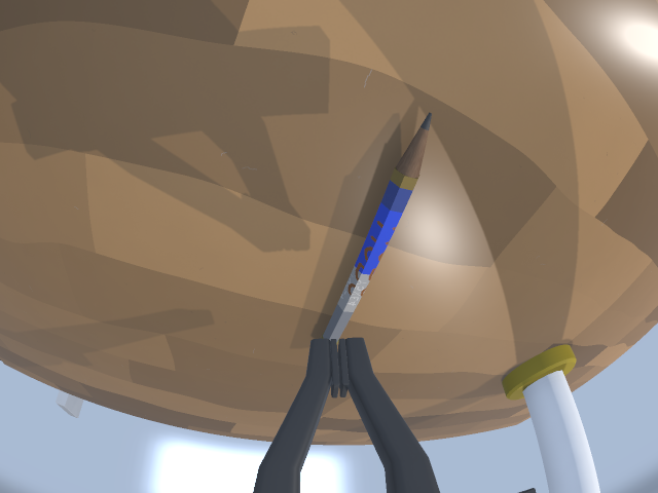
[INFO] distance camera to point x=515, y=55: 78 mm
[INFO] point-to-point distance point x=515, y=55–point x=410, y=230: 83 mm
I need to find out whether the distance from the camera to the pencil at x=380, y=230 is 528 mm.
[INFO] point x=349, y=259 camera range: 136 mm
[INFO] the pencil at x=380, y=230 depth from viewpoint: 114 mm
